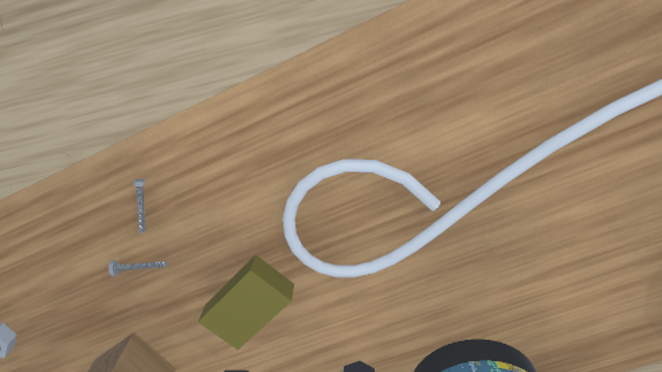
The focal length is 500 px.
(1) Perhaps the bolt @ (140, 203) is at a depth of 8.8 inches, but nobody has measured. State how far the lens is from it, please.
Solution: Approximately 8.7 inches
